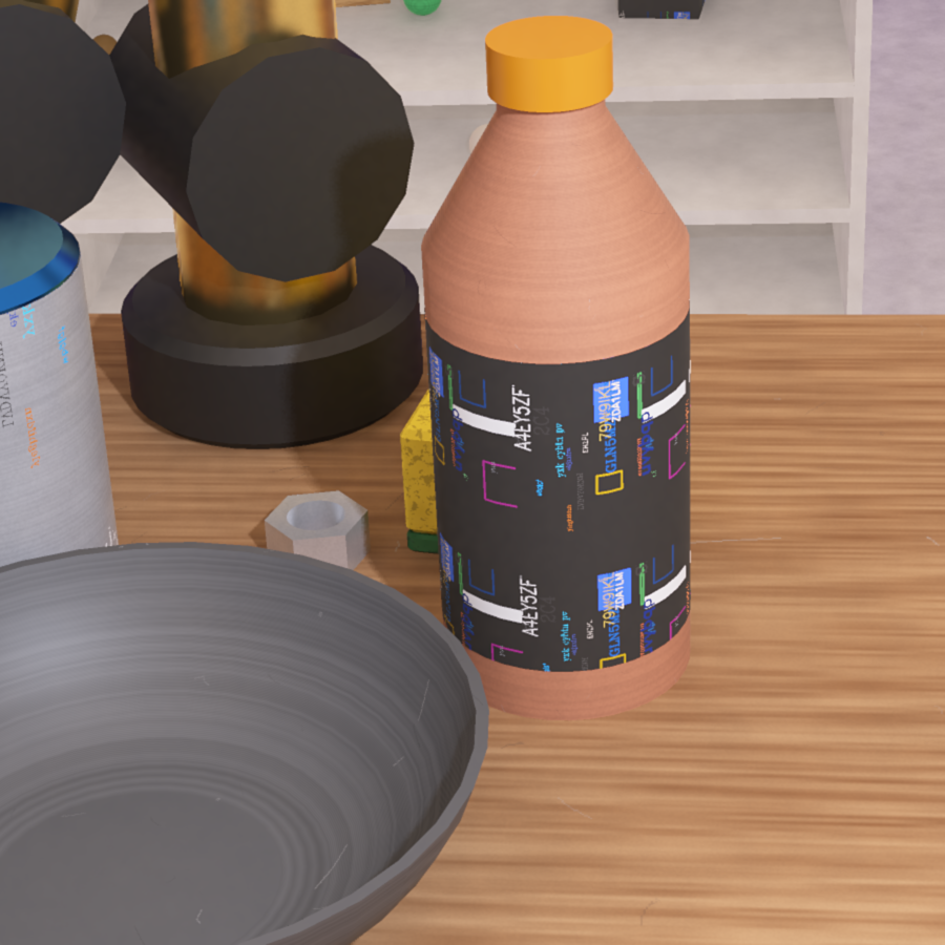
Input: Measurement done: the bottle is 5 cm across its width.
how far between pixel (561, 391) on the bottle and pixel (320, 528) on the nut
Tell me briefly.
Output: 11.6 cm
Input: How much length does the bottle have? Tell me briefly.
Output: 13.9 cm end to end.
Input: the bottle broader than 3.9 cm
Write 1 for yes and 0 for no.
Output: 1
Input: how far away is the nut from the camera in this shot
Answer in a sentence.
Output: The camera is 57.3 cm from the nut.
